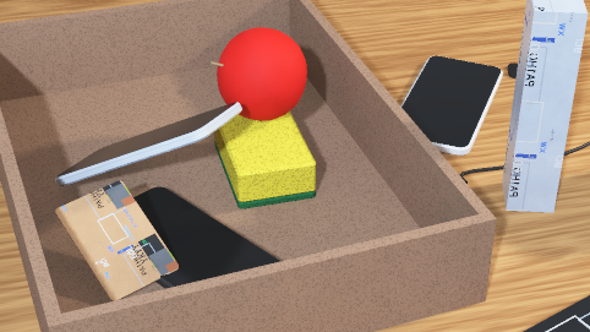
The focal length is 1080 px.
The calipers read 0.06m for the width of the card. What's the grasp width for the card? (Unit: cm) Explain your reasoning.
True size ≈ 6.0 cm, as given
No estimate is needed, so the answer is 6.0 cm.
